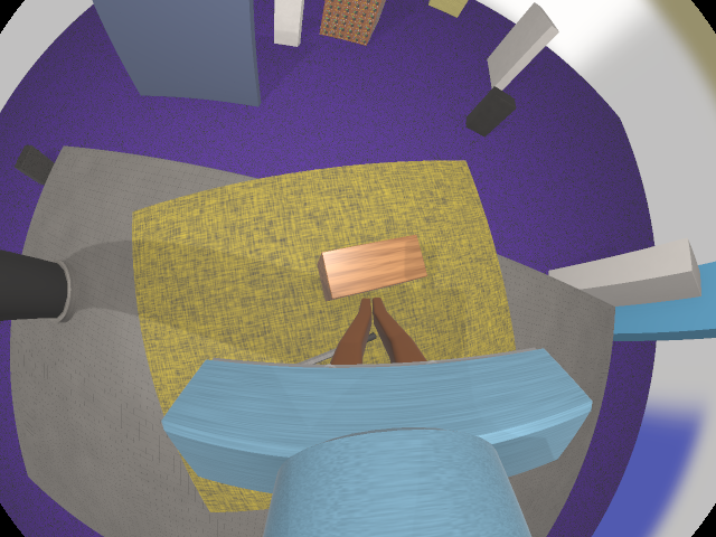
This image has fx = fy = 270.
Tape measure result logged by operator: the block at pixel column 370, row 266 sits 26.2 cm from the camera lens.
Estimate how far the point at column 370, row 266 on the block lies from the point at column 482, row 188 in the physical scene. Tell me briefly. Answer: I get 149.9 cm.
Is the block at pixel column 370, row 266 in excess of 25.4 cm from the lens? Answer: Yes
